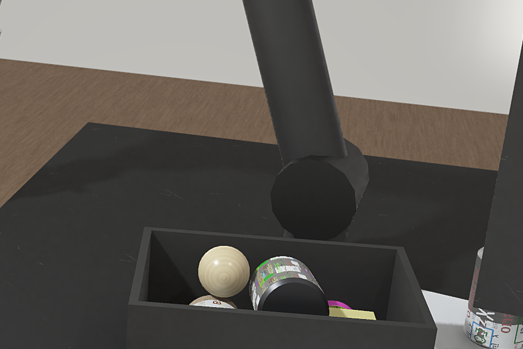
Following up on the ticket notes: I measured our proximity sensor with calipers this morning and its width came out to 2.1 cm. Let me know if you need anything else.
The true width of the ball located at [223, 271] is 5.5 cm.
